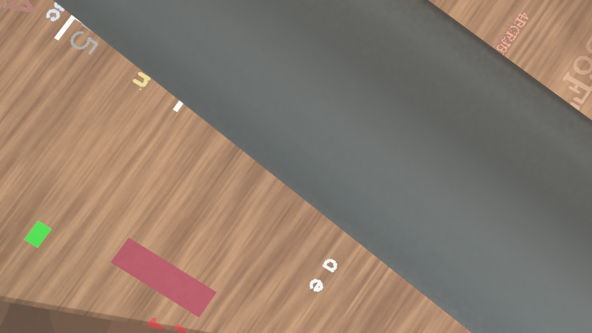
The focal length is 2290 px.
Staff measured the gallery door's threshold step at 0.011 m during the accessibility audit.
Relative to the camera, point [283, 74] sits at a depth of 0.684 m.
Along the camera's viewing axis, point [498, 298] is 0.658 m out.
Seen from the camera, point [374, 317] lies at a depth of 0.991 m.
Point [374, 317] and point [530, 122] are 0.335 m apart.
